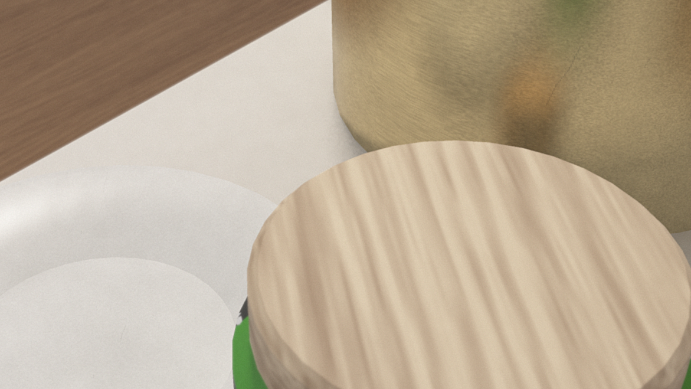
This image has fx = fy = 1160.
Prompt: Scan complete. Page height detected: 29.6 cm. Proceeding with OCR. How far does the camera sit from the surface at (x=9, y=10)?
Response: It's roughly 219.4 cm from the lens.

